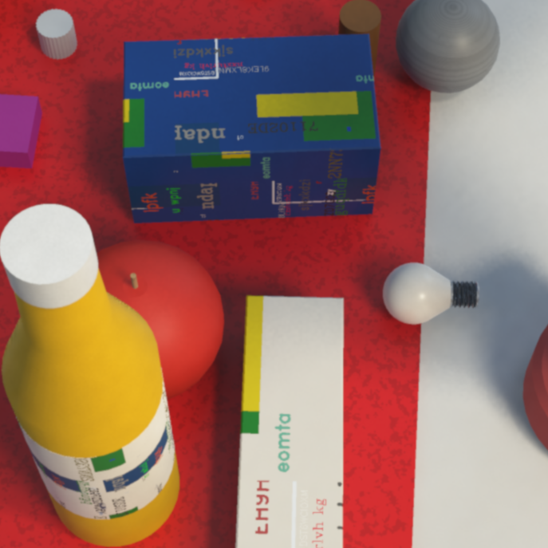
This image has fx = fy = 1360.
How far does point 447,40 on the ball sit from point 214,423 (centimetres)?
23.4
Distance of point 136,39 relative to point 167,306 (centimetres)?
21.8
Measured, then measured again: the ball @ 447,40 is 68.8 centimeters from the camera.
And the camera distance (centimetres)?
68.8
